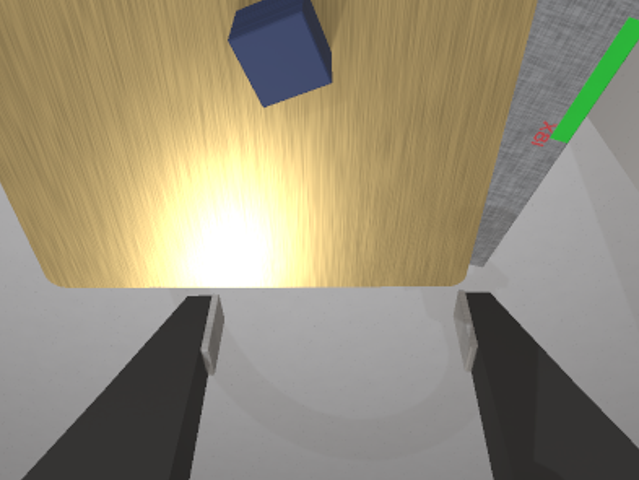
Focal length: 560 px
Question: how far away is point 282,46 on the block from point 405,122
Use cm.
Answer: ~12 cm.

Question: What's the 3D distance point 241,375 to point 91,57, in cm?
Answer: ~171.2 cm.

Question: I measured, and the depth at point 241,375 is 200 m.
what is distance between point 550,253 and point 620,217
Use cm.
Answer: ~20.3 cm.

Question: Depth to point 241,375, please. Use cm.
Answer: Roughly 196.6 cm. The 200 m figure must have the wrong number or unit.

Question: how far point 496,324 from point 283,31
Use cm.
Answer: ~22.6 cm.

